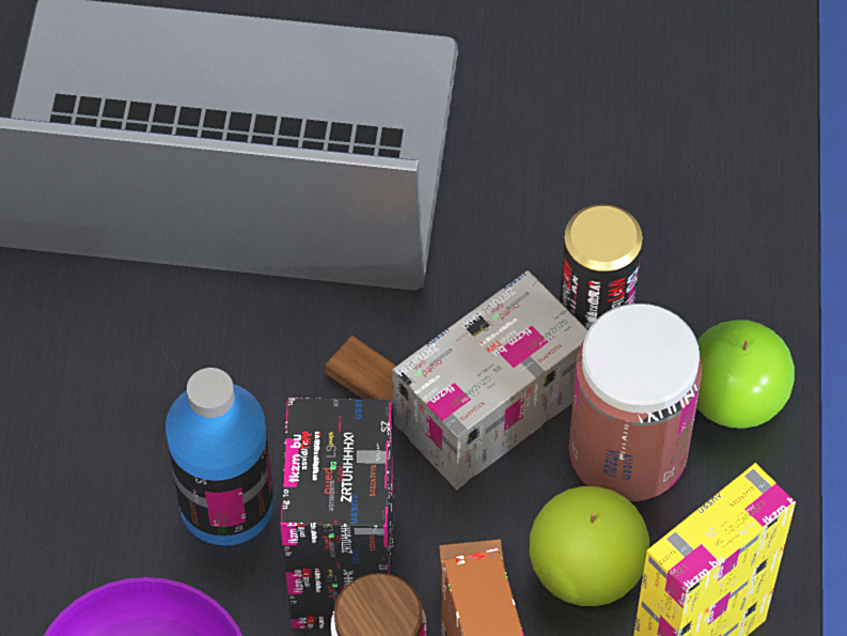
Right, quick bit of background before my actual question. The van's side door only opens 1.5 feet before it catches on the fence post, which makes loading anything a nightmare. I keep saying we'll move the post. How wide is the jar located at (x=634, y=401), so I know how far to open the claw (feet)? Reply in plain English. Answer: I'd say 0.3 feet.
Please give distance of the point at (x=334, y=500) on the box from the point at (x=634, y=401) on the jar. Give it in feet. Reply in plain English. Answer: That's roughly 0.7 feet.
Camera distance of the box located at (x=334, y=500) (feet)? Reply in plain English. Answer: Roughly 5.9 feet from the viewpoint.
